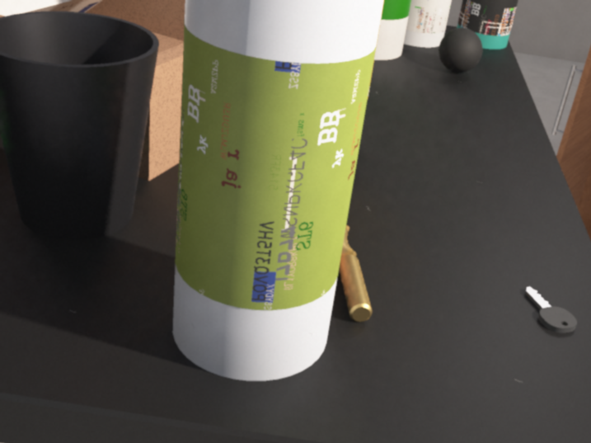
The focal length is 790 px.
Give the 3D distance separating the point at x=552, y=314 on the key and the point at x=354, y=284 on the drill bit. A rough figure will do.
around 11 cm
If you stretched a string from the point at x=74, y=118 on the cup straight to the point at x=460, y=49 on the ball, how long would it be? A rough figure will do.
around 46 cm
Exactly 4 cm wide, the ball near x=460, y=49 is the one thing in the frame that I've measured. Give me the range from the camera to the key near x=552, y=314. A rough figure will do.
around 42 cm
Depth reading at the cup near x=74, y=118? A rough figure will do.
around 38 cm
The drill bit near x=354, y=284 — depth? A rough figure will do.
around 41 cm
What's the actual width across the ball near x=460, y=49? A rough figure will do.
4 cm
